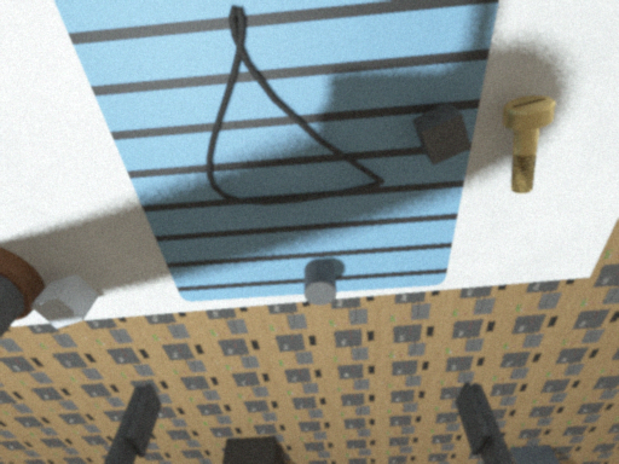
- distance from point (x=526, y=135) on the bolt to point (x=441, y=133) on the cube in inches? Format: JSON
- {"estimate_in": 2.5}
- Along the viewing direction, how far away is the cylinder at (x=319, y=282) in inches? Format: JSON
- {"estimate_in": 12.3}
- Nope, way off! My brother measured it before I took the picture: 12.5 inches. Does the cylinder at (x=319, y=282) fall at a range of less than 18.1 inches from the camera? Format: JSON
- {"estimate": true}
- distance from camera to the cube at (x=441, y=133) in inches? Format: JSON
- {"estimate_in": 9.6}
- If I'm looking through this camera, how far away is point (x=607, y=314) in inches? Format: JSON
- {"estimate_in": 61.4}
